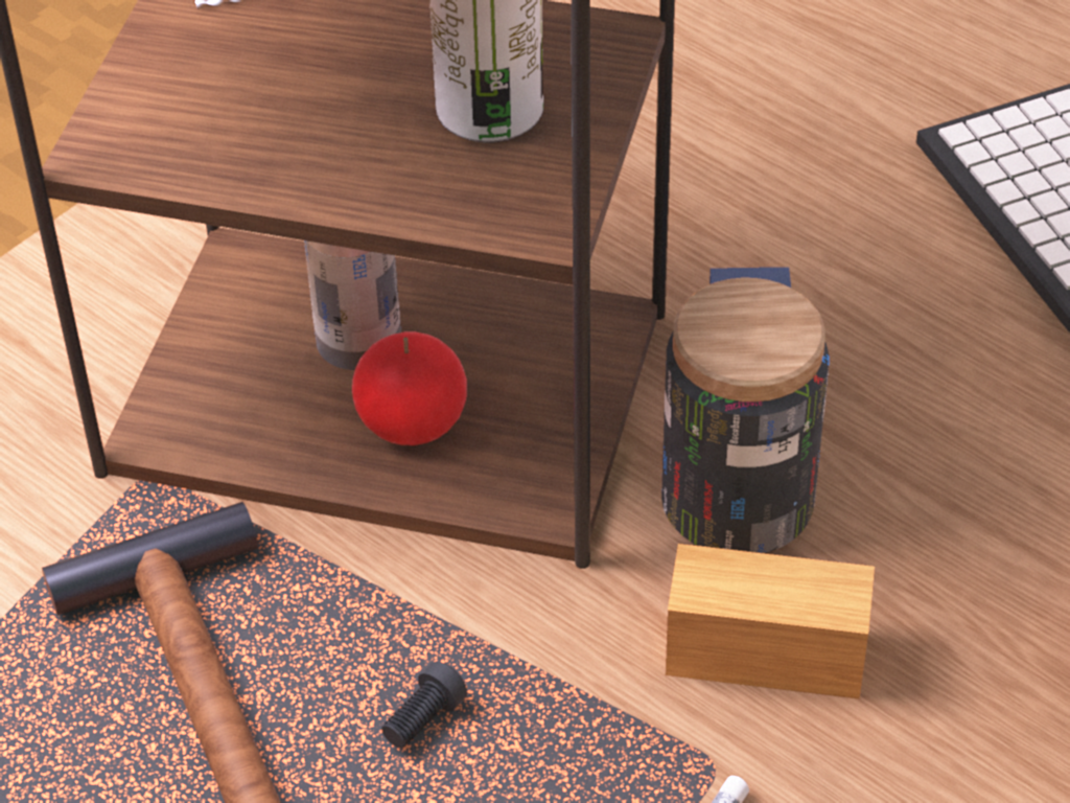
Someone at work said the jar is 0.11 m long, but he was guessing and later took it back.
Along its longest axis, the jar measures 0.15 m.
